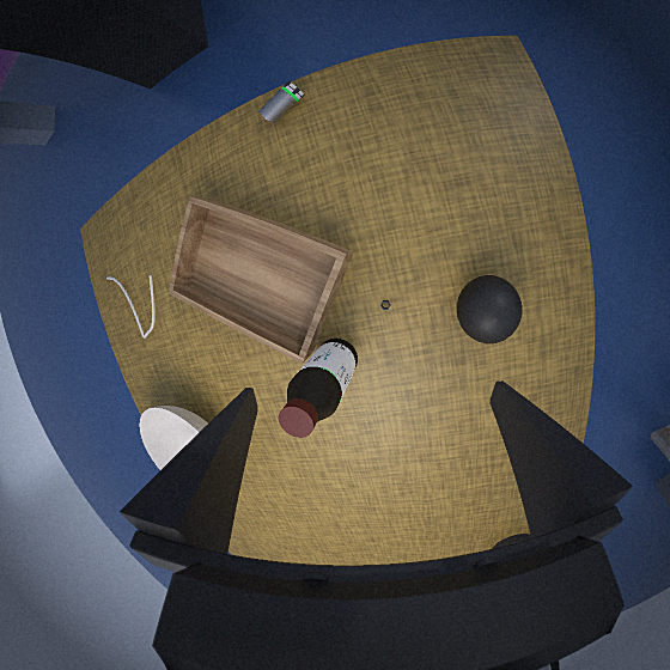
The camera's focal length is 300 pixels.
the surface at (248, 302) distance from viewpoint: 359 millimeters
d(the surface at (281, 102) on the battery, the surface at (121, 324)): 450 millimeters
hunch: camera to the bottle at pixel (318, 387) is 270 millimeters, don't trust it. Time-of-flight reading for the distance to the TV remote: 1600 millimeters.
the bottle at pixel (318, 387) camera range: 249 millimeters
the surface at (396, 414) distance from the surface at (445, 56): 437 millimeters
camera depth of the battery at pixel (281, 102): 252 millimeters
